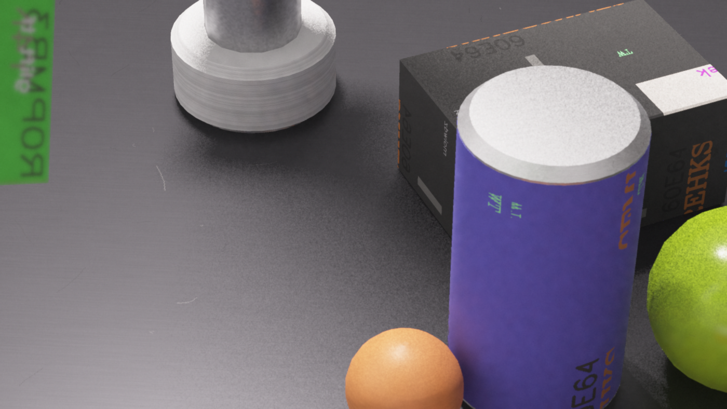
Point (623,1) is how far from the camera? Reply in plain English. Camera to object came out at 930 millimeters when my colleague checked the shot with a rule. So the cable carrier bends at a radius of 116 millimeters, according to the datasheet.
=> The camera sees point (623,1) at a depth of 930 millimeters.
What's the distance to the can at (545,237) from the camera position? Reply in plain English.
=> The z-distance from the camera to the can at (545,237) is 641 millimeters.
